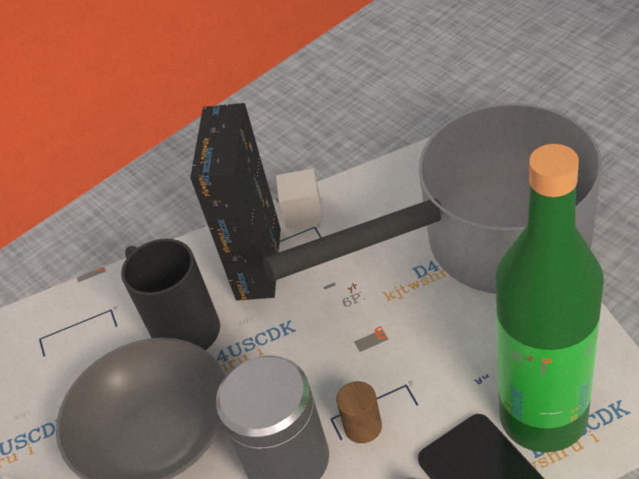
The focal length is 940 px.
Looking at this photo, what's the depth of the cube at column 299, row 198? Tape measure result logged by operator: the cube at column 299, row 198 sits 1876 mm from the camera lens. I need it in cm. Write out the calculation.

Distance from the camera = 187.6 cm (given)
There's nothing to calculate: the depth is 187.6 cm.
